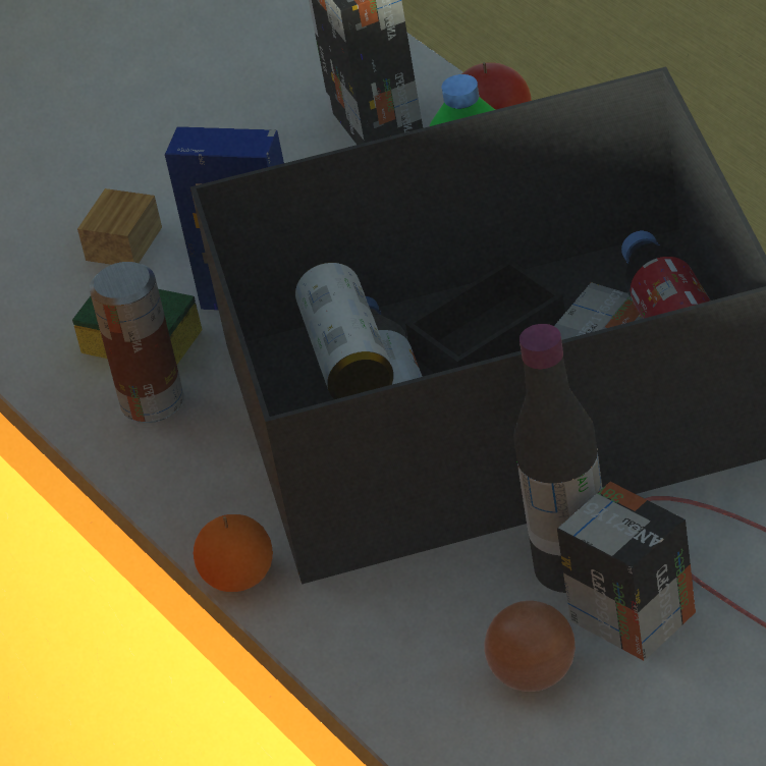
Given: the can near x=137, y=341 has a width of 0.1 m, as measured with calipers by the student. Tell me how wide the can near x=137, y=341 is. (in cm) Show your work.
Real size = 10.0 cm (from the question)
No estimate is needed, so the answer is 10.0 cm.
